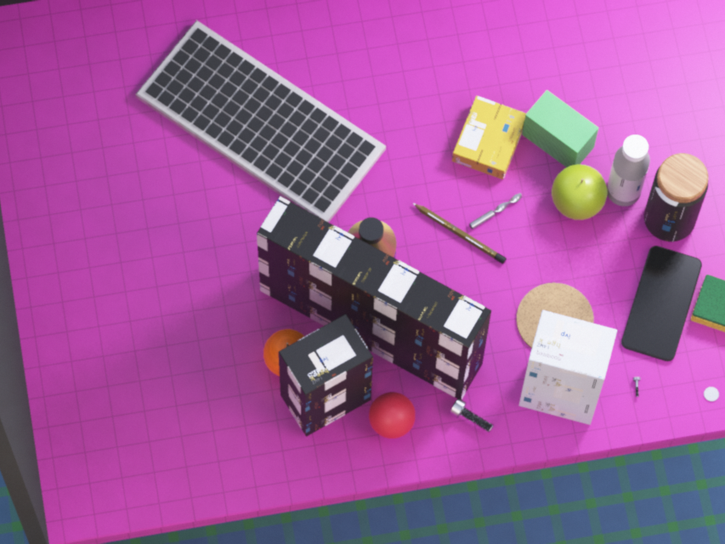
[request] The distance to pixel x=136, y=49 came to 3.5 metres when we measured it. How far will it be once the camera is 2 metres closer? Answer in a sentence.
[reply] Going by the figure you gave, it's 1.5 metres.
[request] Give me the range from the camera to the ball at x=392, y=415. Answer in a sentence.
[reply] The depth is 3.27 metres.
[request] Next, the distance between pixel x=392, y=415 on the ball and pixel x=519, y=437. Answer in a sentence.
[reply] I get 0.17 metres.
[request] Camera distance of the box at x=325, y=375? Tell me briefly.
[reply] 3.17 metres from the camera.
